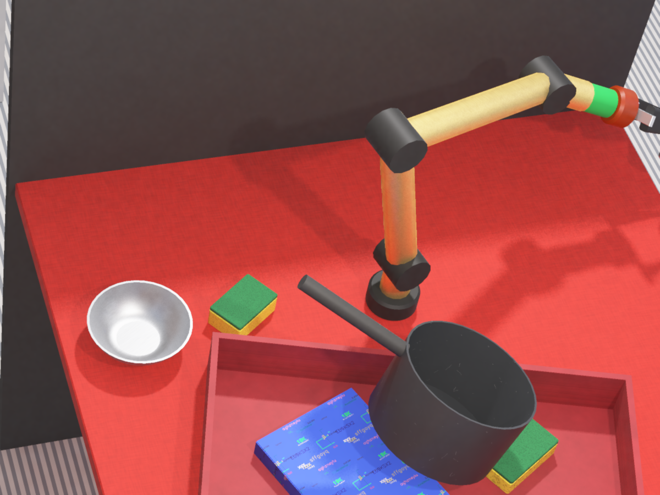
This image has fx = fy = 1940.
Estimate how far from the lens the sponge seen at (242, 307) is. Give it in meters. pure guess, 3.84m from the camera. 2.8m
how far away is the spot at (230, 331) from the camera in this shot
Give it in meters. 2.79m
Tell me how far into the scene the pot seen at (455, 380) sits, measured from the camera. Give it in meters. 2.73m
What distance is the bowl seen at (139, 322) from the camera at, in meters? 2.79m
